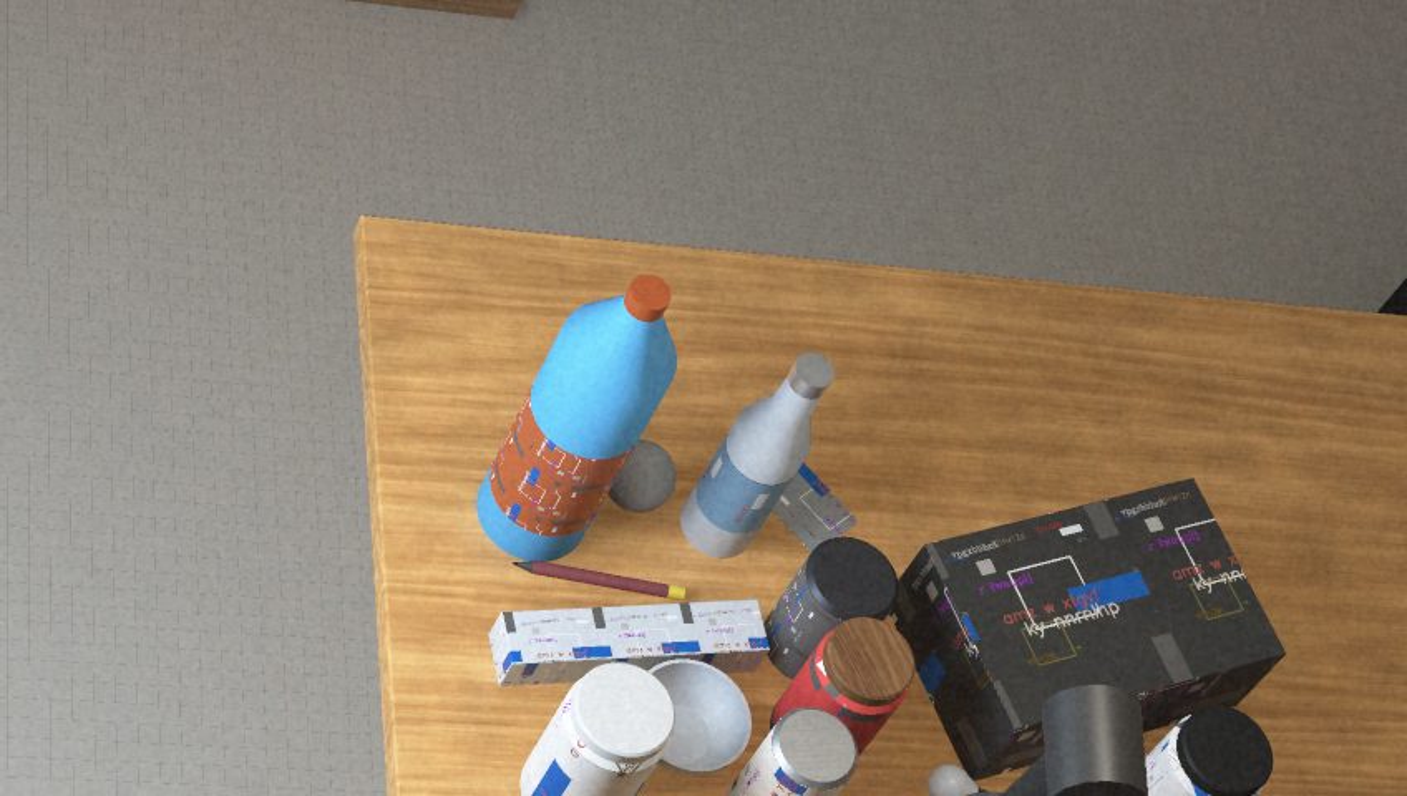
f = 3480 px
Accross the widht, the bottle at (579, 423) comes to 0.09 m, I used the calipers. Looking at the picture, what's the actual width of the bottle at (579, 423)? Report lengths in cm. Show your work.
True size = 9.0 cm (given)
No estimate is needed, so the answer is 9.0 cm.
